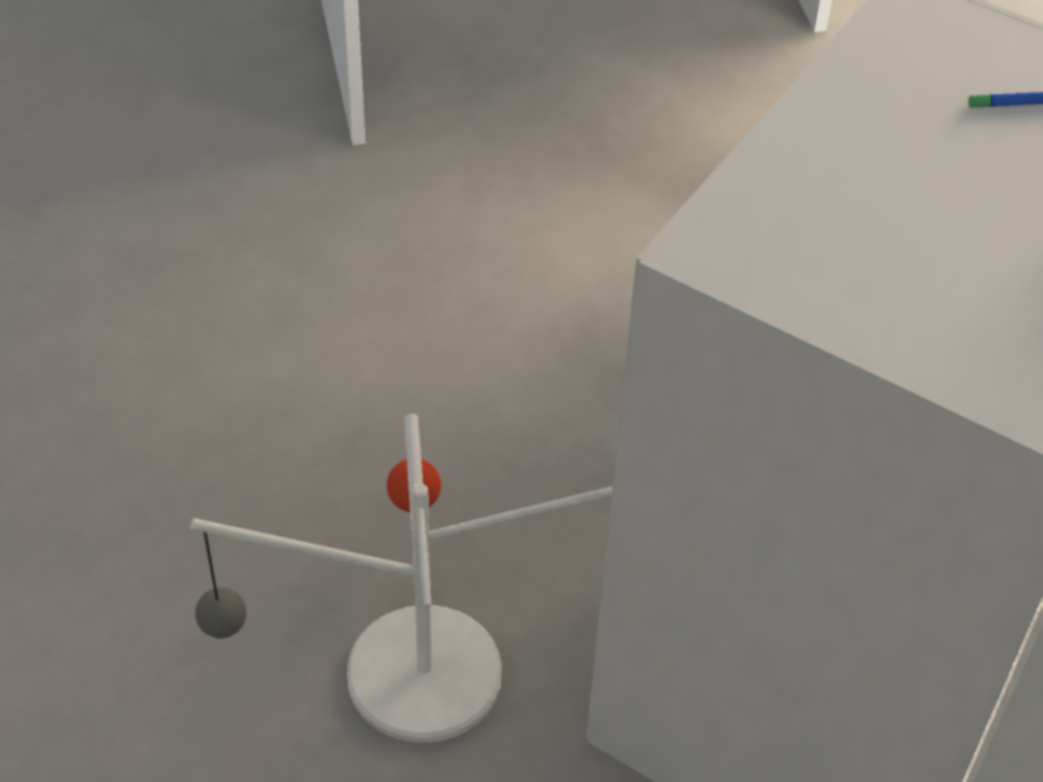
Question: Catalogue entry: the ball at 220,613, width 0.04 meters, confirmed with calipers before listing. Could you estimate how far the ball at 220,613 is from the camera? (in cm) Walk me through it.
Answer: True size = 4.0 cm (as stated)
Edge pixels: (196, 613), (245, 613)
Size in the image = 245 - 196 = 49 px
Focal length: about 1790 px
Distance from the camera = focal length * true size / size in the image = 1790 * 4.0 / 49 = 146.1 cm
